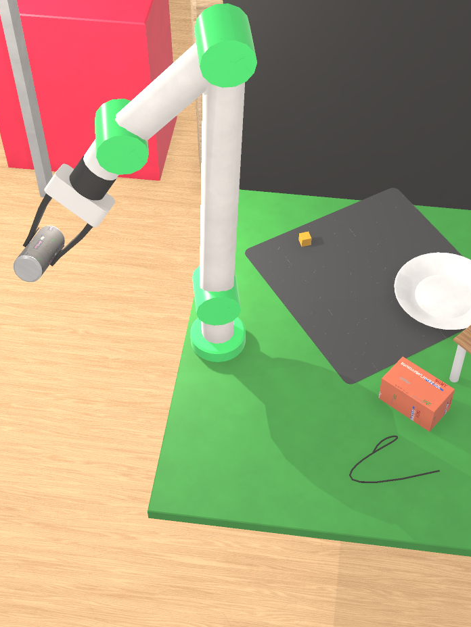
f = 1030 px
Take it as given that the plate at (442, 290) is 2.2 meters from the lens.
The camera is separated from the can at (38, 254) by 1.8 meters.
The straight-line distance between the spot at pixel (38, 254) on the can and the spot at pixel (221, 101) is 0.4 meters.
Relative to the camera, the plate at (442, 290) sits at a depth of 2.2 meters.
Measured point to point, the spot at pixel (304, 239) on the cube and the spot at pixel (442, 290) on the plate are 0.3 meters apart.
